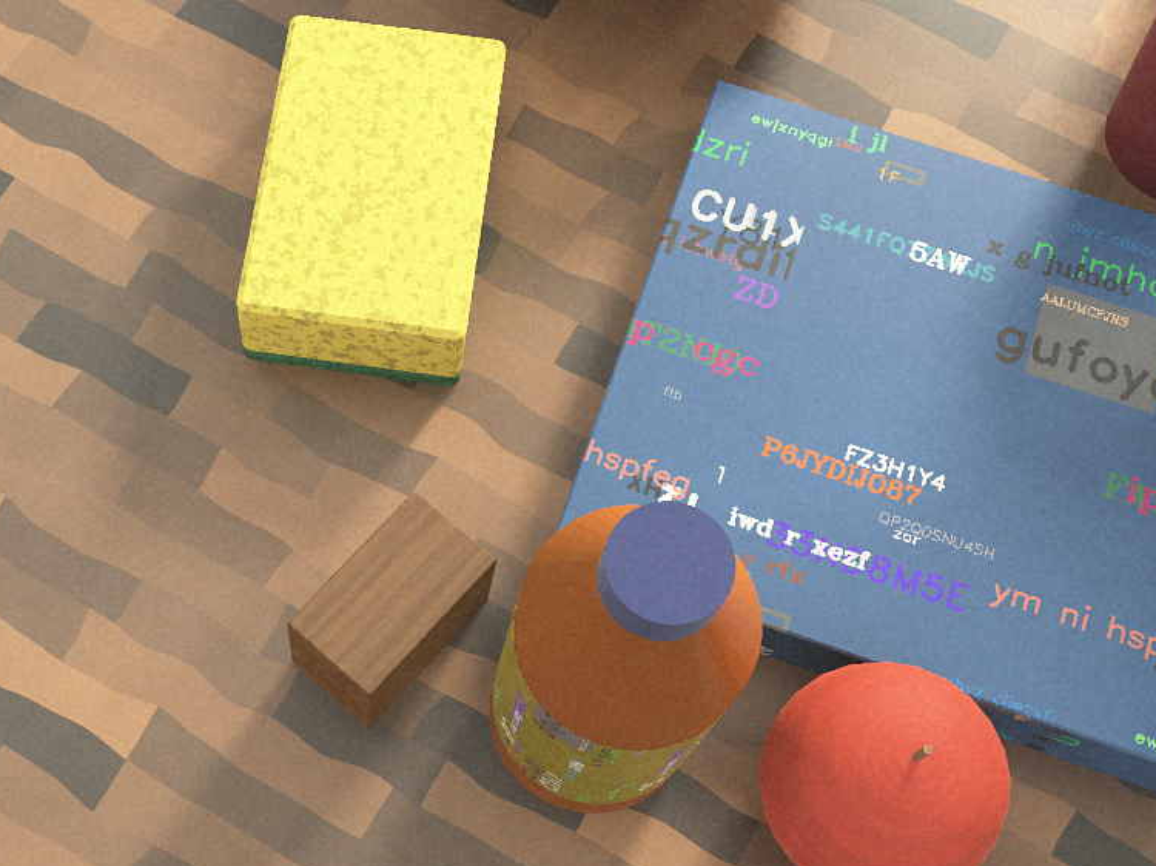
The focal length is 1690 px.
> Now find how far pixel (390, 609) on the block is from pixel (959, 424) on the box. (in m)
0.189m
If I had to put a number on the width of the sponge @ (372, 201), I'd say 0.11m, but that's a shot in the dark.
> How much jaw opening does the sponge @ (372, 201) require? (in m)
0.071m
